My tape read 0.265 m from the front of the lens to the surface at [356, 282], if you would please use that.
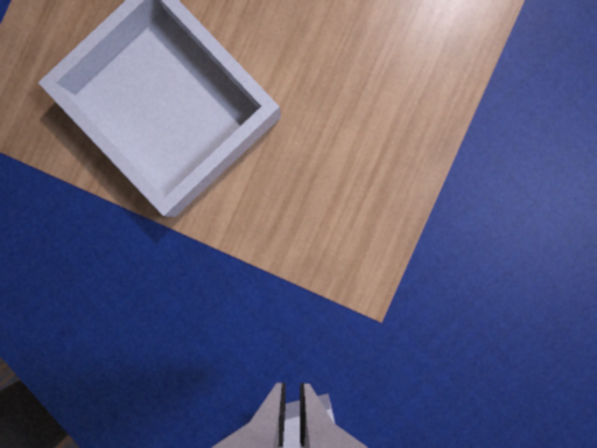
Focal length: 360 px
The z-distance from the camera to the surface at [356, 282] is 0.265 m.
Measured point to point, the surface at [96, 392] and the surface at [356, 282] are 0.209 m apart.
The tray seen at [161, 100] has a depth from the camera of 0.262 m.
